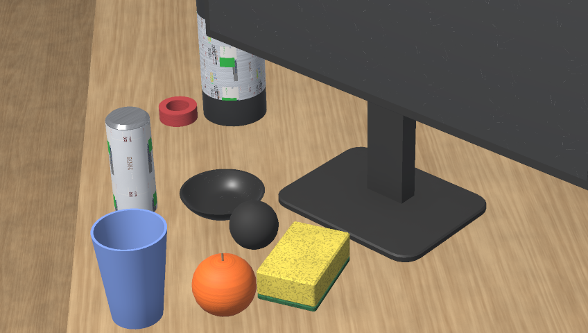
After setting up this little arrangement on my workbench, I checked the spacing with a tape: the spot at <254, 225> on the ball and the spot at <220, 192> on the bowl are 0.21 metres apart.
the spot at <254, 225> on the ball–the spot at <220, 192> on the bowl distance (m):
0.21
